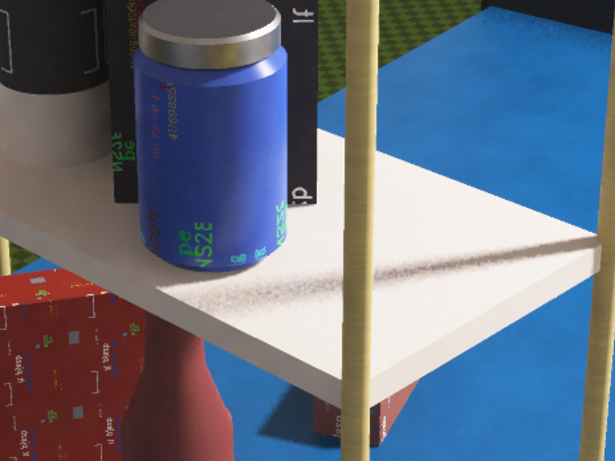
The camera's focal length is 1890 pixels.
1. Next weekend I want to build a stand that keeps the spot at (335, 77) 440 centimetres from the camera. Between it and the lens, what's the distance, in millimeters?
3895 millimetres
